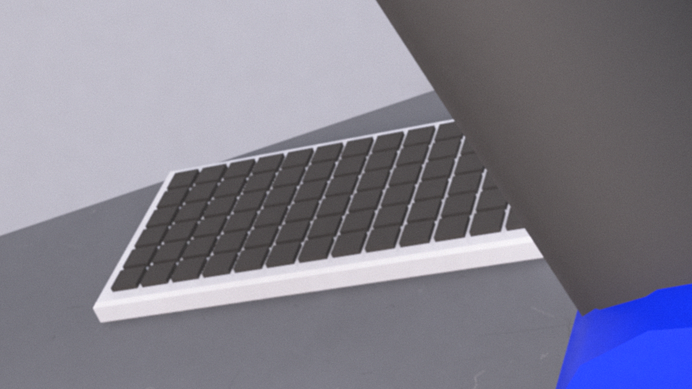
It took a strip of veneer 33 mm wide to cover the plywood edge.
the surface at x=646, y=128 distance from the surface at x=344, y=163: 571 mm
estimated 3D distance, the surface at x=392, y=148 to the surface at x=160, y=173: 1878 mm
